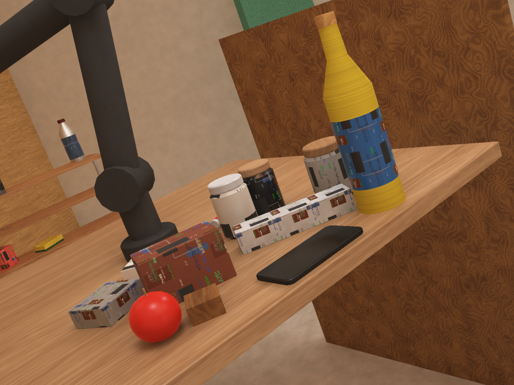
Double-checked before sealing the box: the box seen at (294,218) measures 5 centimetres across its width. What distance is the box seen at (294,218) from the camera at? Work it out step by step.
True span = 5.0 cm (from the question)
Edges: (289, 204), (300, 232)
Span in pixels = sqrt((300 - 289)^2 + (232 - 204)^2) = 30 px
Focal length: about 620 px
Depth = focal length * true span / span in pixels = 620 * 5.0 / 30 = 103.3 cm
